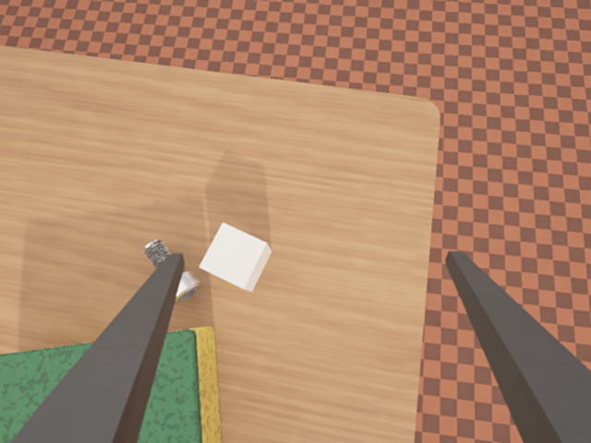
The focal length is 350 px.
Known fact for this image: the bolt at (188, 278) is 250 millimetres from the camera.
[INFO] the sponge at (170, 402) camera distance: 203 millimetres
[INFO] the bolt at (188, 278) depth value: 250 millimetres
